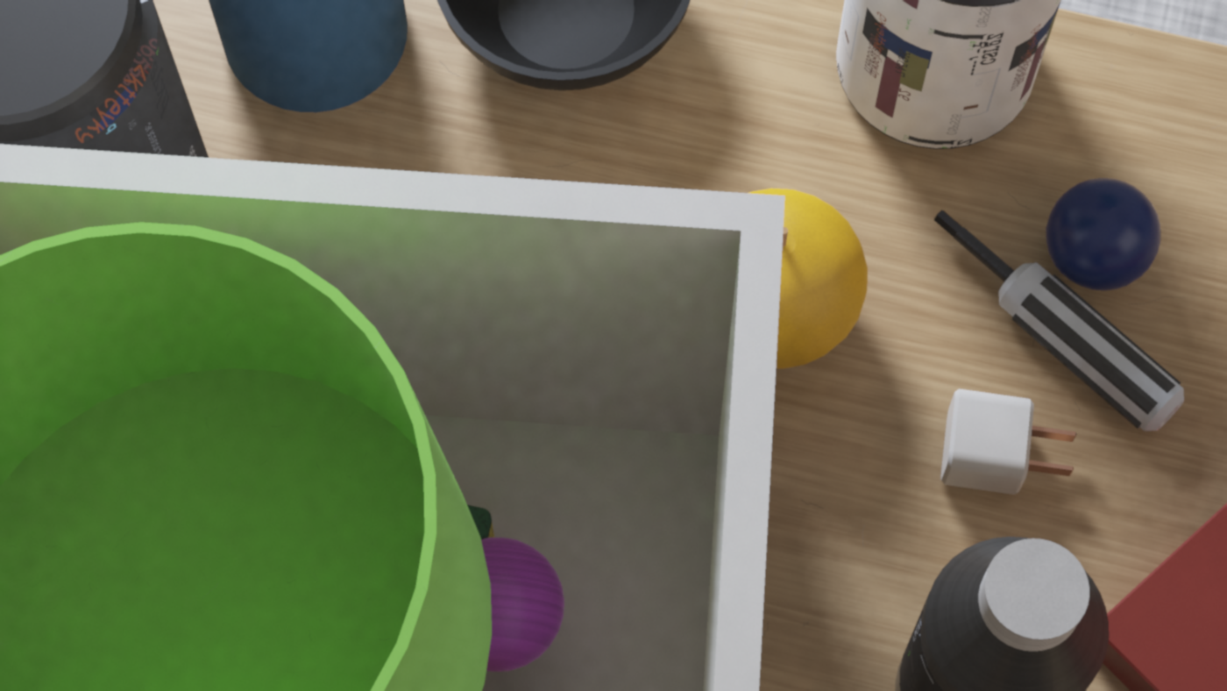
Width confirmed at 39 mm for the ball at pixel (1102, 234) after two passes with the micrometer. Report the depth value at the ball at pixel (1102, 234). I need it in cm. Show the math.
True size = 3.9 cm (from the question)
Opposite edges: (1046, 234), (1159, 234)
Size in the image = 1159 - 1046 = 113 px
Focal length ≈ 2360 px
Depth = focal length * true size / size in the image = 2360 * 3.9 / 113 = 81.5 cm
